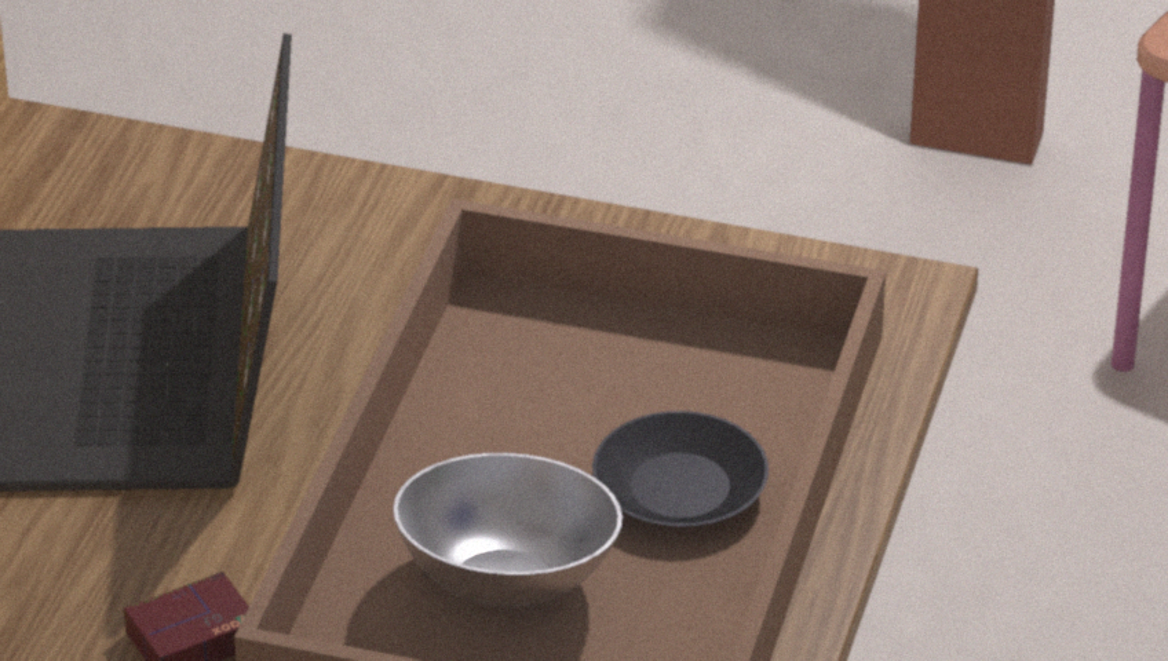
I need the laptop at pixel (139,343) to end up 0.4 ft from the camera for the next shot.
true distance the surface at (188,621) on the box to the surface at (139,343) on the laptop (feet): 1.3
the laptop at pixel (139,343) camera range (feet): 12
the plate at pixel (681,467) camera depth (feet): 11.6
